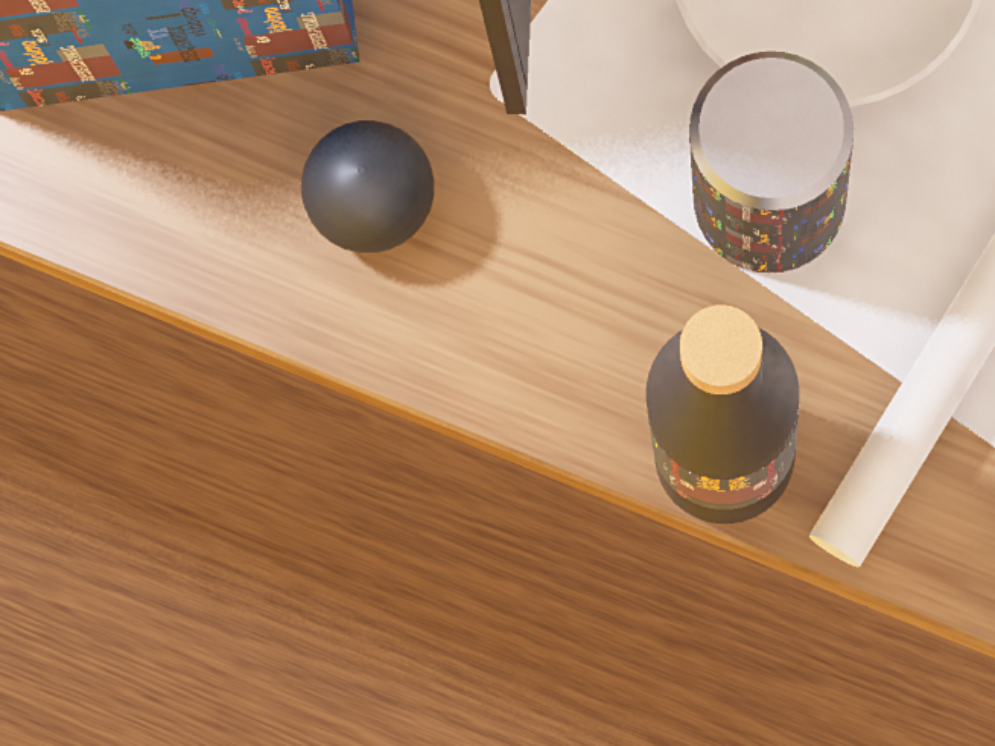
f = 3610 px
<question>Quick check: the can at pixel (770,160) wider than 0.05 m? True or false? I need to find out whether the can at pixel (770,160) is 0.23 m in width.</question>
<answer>true</answer>
